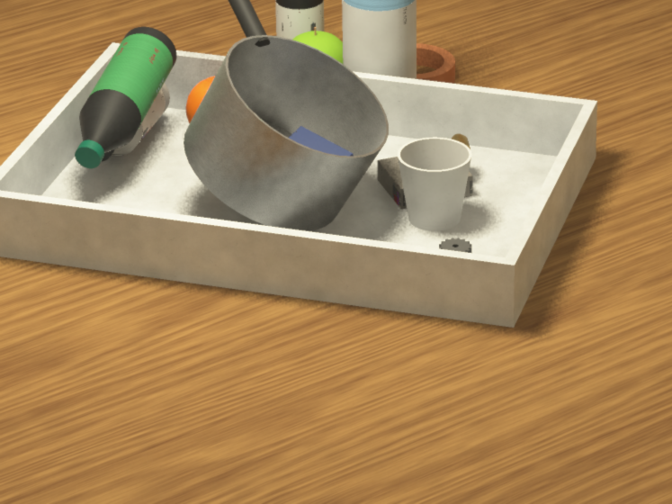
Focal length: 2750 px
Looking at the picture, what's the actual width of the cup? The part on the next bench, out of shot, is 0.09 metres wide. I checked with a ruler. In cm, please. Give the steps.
Distance from the camera ~ 303.8 cm
Endpoints: (402, 184), (466, 184)
Apparent size = 466 - 402 = 64 px
Actual size = distance from the camera * apparent size / focal length = 303.8 * 64 / 2750 = 7.1 cm
